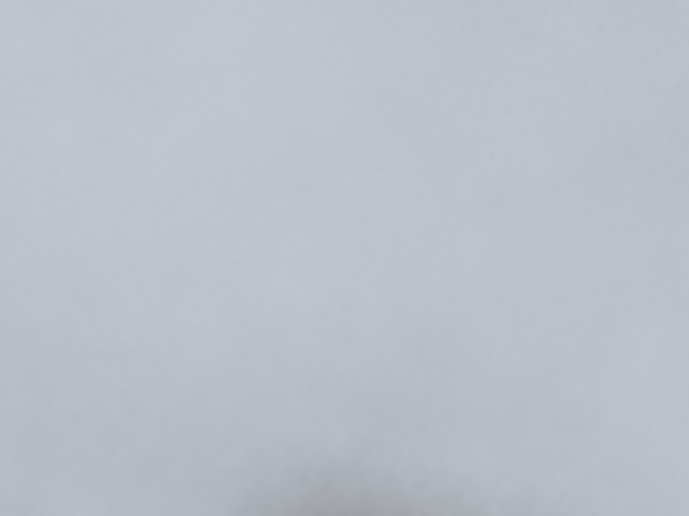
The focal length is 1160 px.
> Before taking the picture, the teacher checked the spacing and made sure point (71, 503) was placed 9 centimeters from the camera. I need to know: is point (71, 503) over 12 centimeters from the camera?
No.
